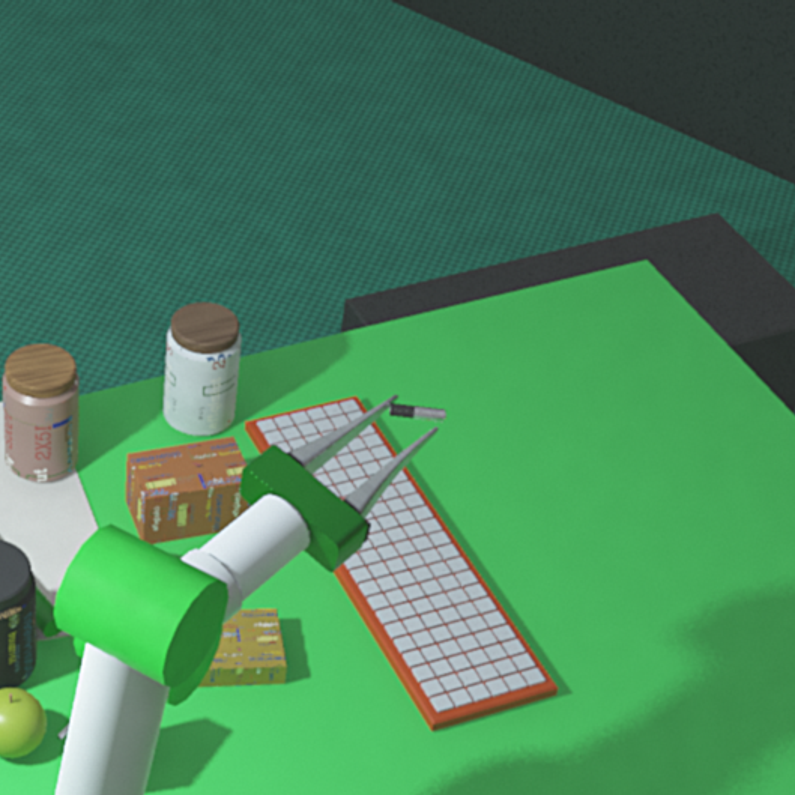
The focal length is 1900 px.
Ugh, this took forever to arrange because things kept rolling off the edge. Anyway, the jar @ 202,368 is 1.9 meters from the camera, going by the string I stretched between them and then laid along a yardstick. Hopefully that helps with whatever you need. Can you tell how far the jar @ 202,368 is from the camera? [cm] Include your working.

Depth ≈ 190.0 cm (as stated)
There's nothing to calculate: the depth is 190.0 cm.
